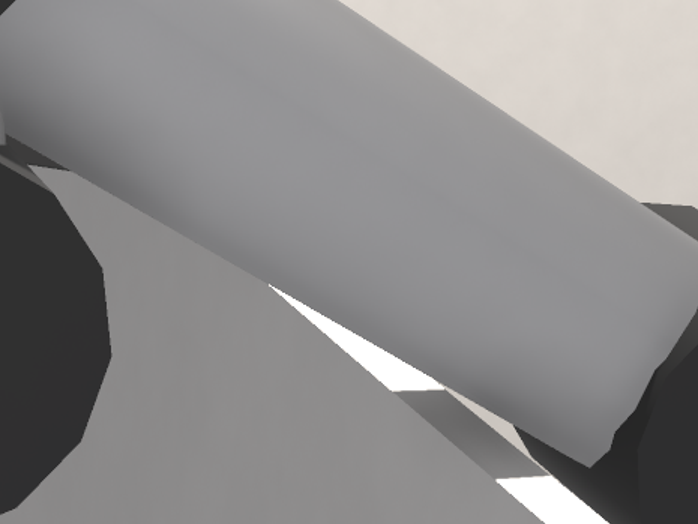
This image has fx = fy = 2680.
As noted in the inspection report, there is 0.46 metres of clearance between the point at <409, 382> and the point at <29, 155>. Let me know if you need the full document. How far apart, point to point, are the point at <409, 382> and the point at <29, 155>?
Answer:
0.46 metres.
